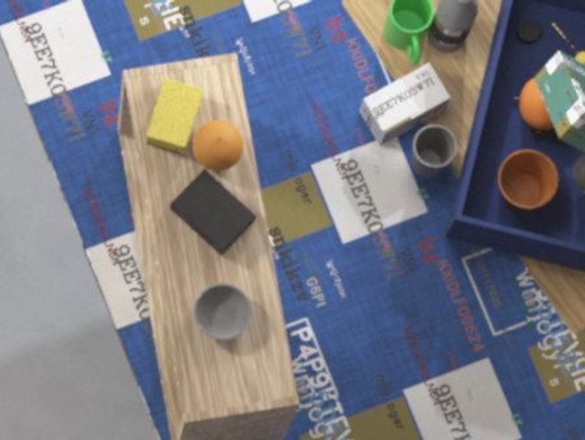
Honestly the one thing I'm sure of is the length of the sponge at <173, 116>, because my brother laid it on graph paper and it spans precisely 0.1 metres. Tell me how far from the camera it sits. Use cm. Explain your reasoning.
Physical span ≈ 10.0 cm (as stated)
Endpoints: (164, 149), (183, 84)
Span in the image = √((183 − 164)² + (149 − 84)²) = 68 px
Focal length ≈ 3350 px
Distance = focal length × physical span ÷ span in the image = 3350 × 10.0 ÷ 68 = 492.6 cm
